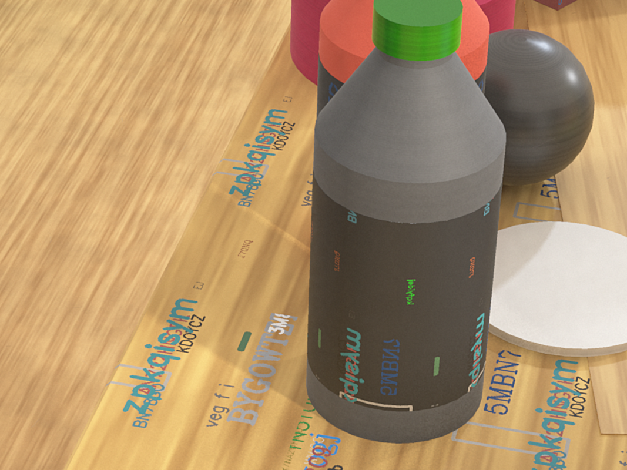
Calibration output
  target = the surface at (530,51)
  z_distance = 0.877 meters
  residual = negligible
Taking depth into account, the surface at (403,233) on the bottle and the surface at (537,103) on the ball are 0.173 meters apart.
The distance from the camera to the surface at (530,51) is 0.877 meters.
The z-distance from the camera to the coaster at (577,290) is 0.843 meters.
